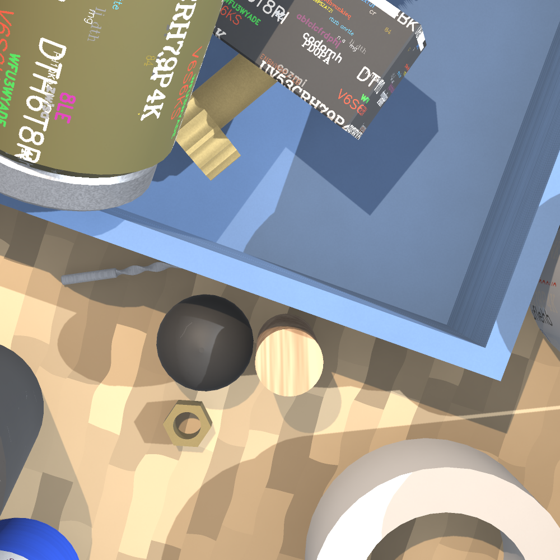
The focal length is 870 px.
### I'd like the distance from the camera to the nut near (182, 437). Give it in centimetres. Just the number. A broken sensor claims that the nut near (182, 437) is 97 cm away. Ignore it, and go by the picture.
40

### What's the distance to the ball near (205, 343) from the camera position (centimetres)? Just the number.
36

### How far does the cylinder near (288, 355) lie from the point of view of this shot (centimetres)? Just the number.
35

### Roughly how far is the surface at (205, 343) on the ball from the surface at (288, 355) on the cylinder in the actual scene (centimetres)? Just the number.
4

